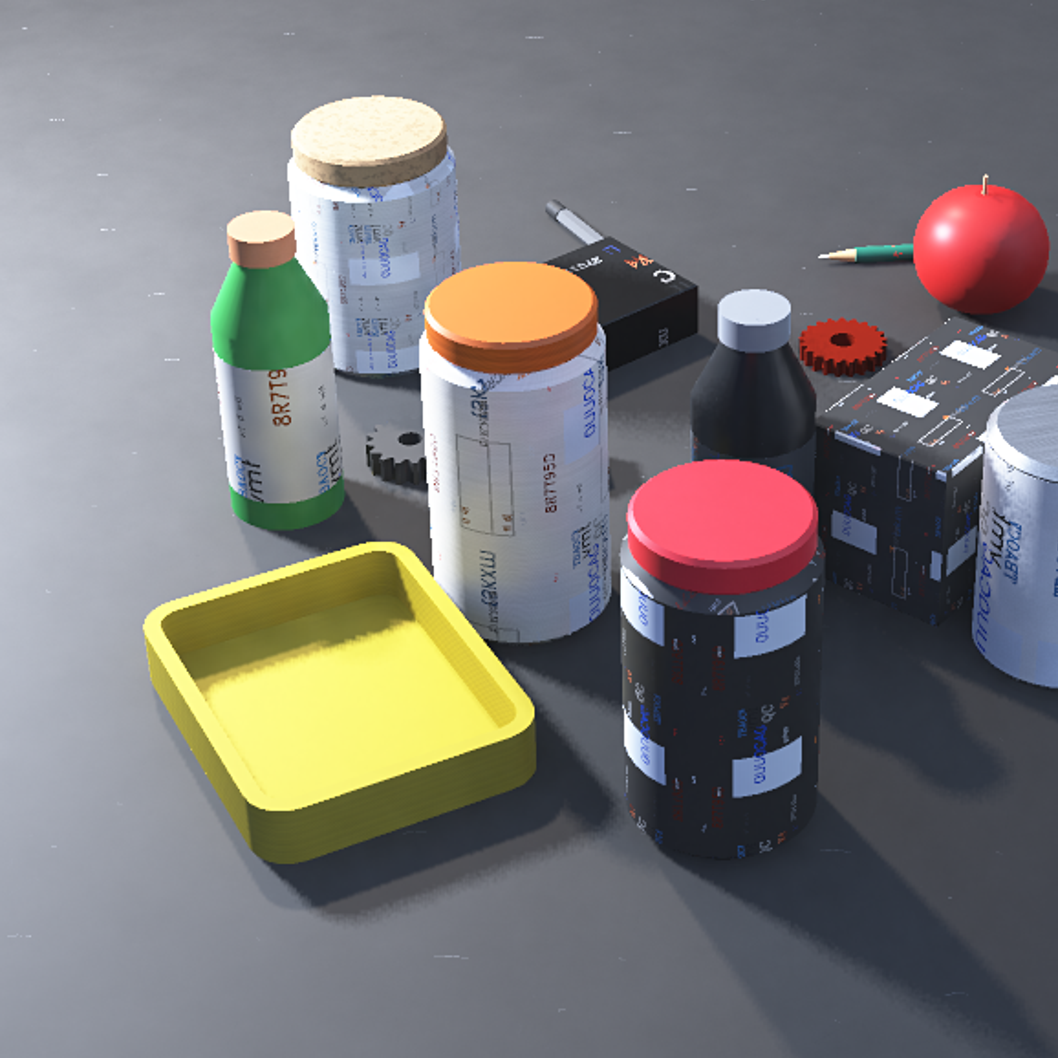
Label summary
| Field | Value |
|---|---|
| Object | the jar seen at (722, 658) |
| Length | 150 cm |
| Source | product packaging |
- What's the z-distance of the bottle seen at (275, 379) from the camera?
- 1133 millimetres
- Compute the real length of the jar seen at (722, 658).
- About 152 millimetres, going by the photo. Is 150 cm a typo?
